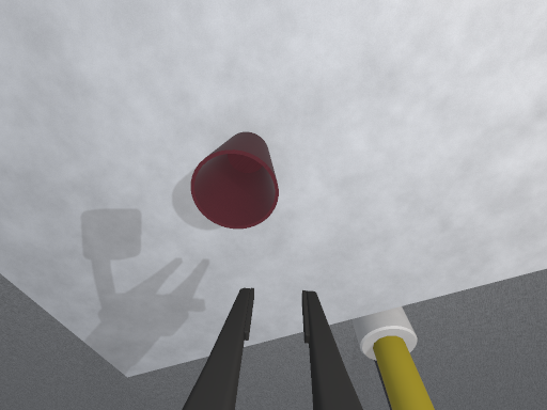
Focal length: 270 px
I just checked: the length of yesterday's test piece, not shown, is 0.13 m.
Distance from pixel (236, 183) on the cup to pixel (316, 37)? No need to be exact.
0.16 m
